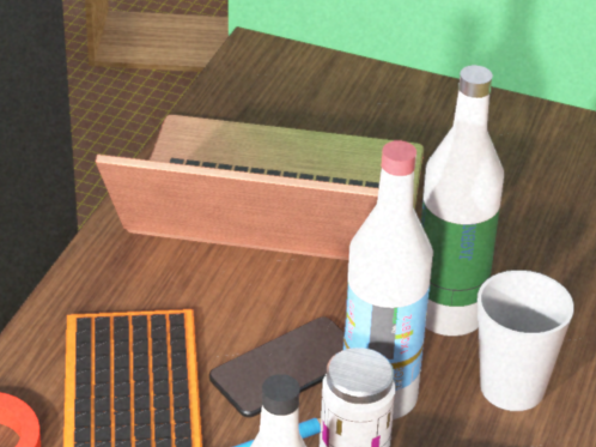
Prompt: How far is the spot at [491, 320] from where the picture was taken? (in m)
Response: 1.54 m

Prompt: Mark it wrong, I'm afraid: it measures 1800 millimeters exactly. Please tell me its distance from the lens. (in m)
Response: 1.8 m

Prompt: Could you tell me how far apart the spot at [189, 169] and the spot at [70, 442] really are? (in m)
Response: 0.34 m

